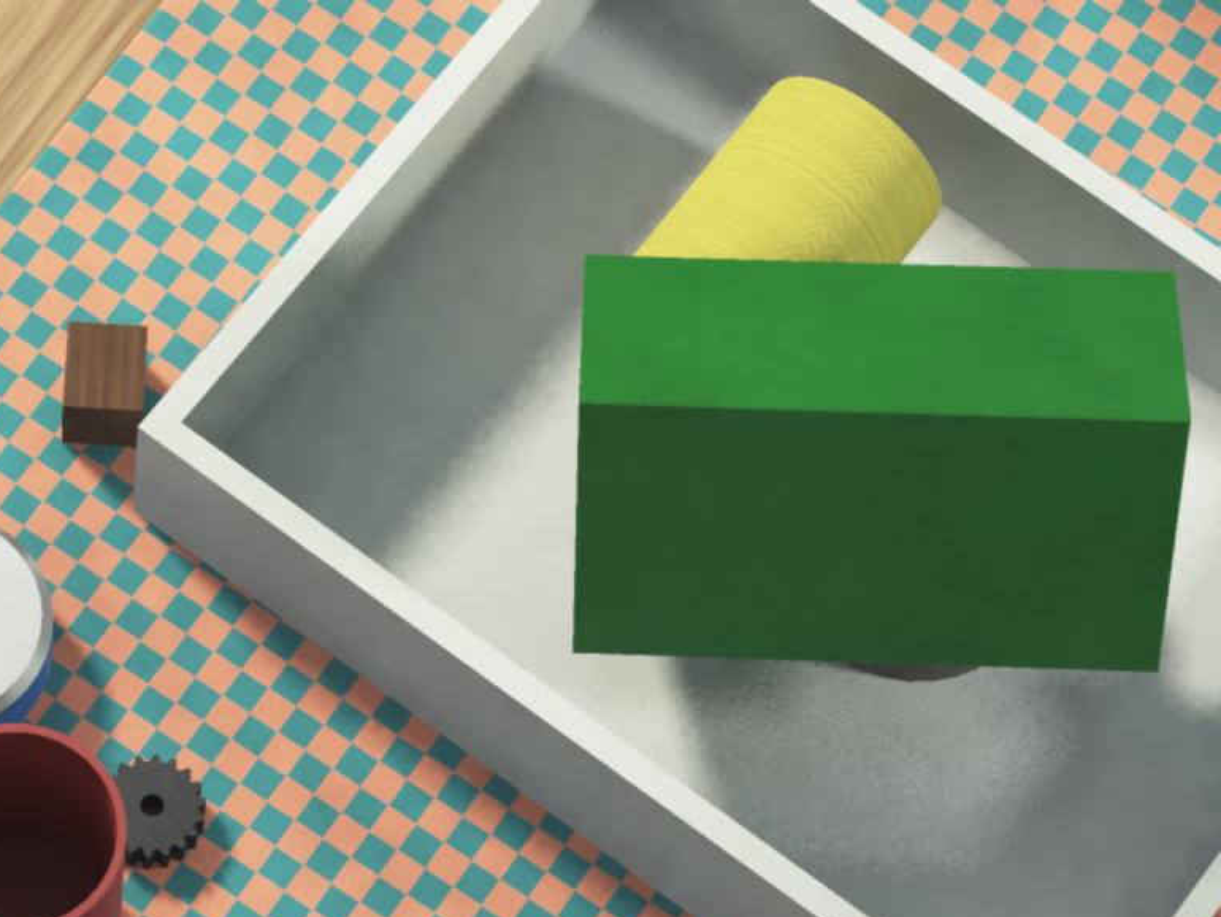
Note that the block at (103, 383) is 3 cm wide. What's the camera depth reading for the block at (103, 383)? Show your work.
True size ~ 3.0 cm (given)
Endpoints: (64, 381), (143, 386)
Apparent size = sqrt((143 - 64)**2 + (386 - 381)**2) = 79 px
Focal length ~ 4770 px
Depth = focal length * true size / apparent size = 4770 * 3.0 / 79 = 181.1 cm
